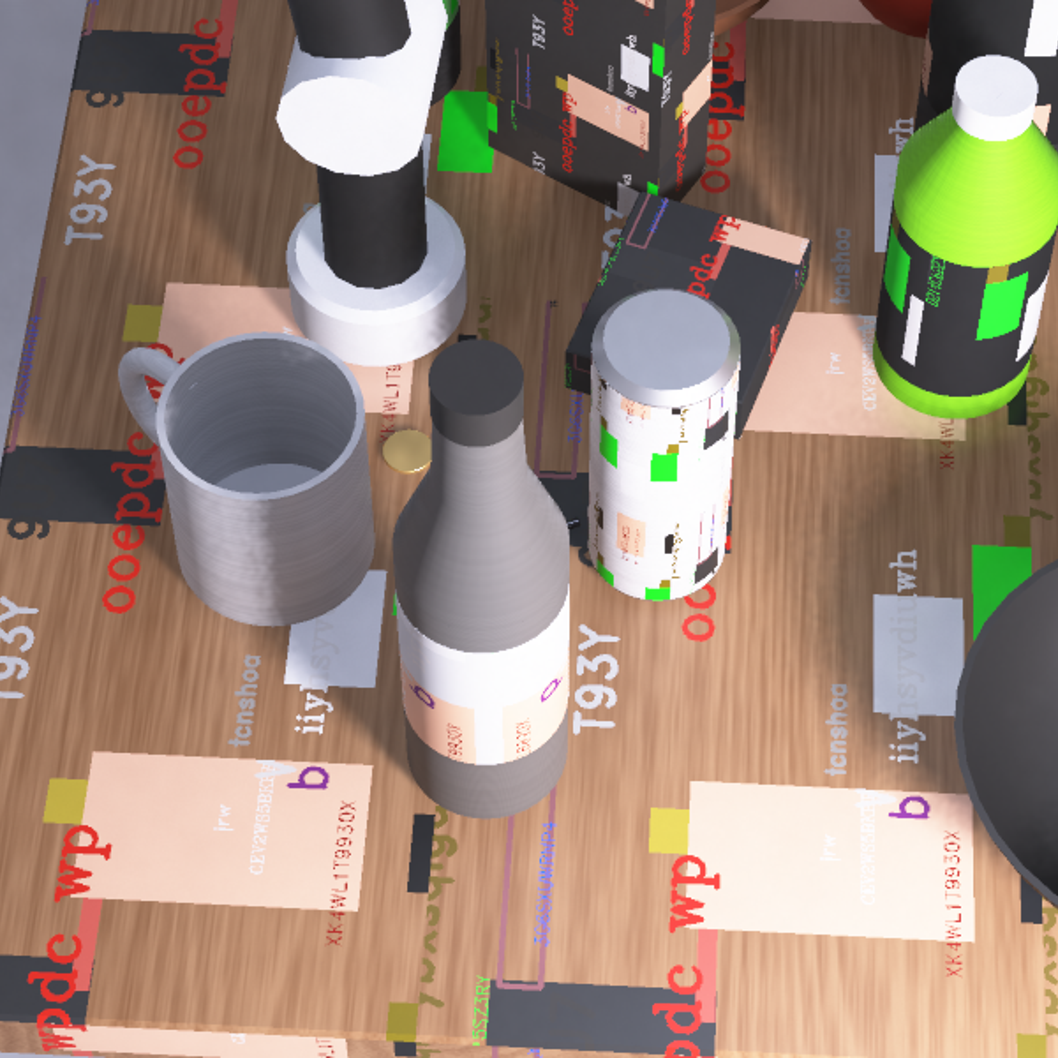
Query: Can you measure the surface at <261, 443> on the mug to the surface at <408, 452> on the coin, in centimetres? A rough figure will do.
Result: Around 6cm, point to point.
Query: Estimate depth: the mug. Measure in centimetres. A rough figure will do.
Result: Looks like 127cm.
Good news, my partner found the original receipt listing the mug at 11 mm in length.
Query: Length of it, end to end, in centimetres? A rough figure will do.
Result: 11 mm can't be right. It looks like about 11cm.
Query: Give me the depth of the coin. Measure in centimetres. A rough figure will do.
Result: 129cm from the camera.
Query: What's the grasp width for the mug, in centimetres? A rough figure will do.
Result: Around 7cm, I'd say.
